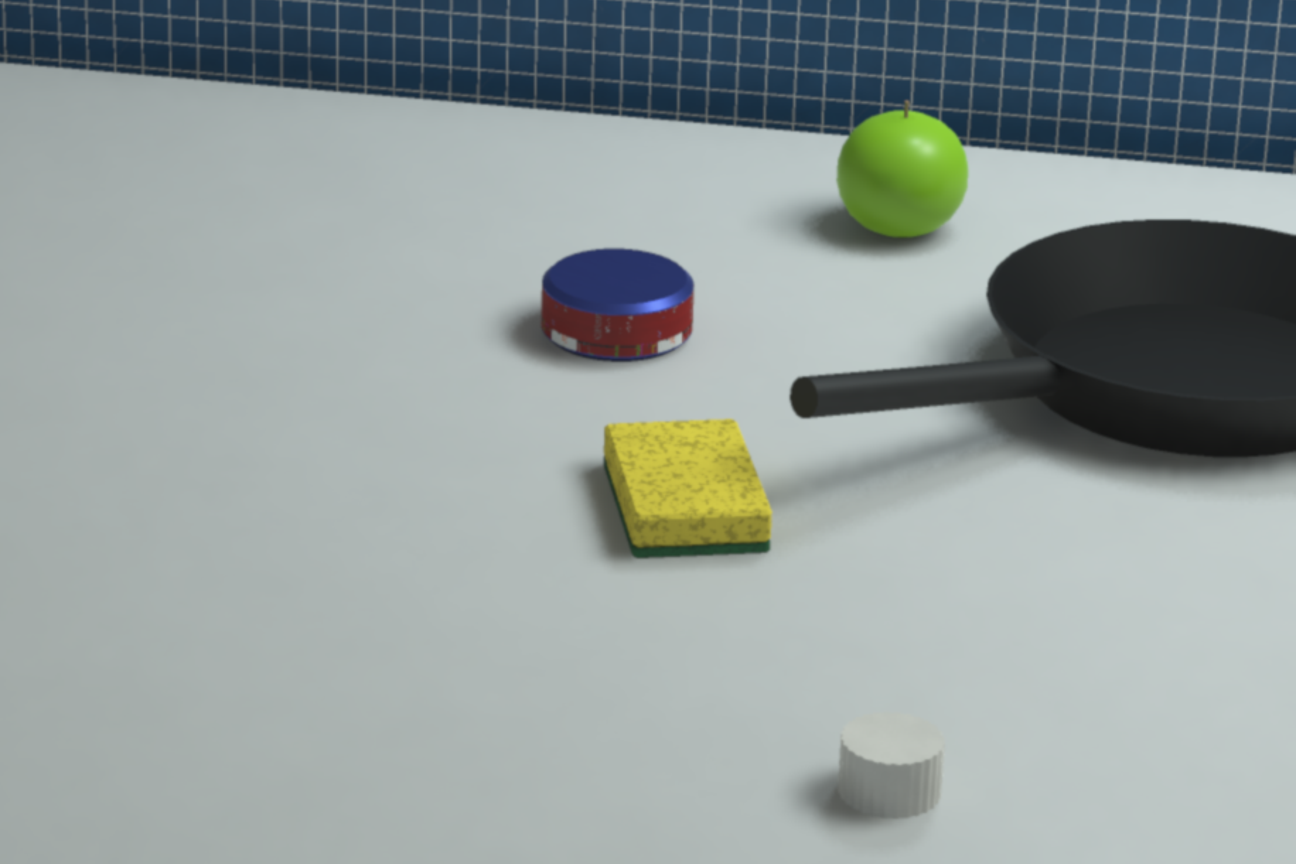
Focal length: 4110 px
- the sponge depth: 2.08 m
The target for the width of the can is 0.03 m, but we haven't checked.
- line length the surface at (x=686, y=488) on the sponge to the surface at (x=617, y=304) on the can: 0.2 m
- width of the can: 0.08 m
